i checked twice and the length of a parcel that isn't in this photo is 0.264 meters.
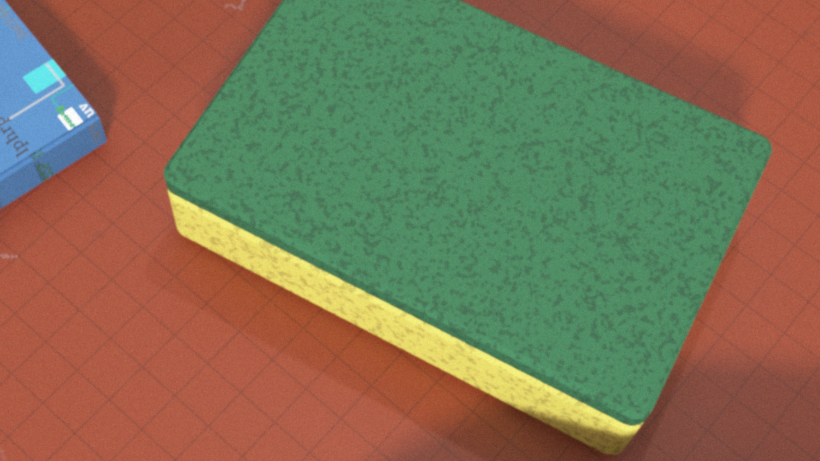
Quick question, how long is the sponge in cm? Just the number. 10.3
